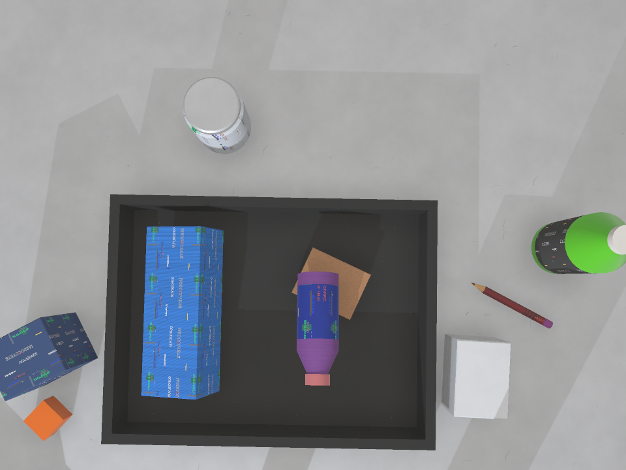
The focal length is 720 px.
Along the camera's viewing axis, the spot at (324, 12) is 38 inches out.
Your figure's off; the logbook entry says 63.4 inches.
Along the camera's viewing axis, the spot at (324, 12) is 63.4 inches out.
